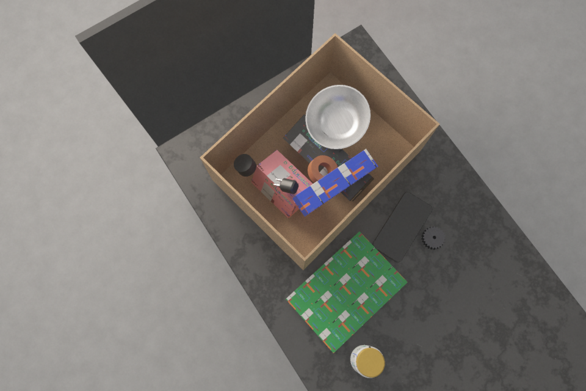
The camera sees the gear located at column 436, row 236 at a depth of 116.8 cm.
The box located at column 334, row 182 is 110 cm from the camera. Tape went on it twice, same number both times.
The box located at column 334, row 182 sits 110 cm from the camera.
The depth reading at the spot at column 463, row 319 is 117.7 cm.
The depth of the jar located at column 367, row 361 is 105.5 cm.
